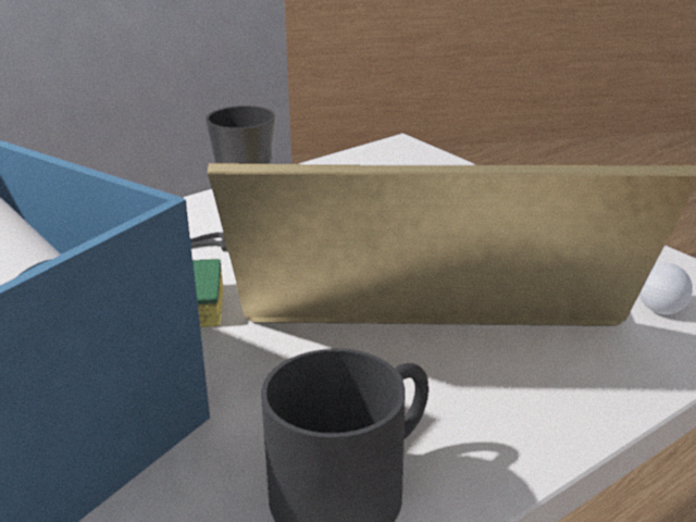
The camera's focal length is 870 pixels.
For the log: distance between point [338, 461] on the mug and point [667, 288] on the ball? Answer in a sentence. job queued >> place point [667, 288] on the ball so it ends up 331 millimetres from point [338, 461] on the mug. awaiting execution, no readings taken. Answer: The direct distance between point [338, 461] on the mug and point [667, 288] on the ball works out to 357 millimetres.
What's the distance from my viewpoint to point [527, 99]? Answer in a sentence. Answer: The distance between the lens and point [527, 99] is 3471 millimetres.
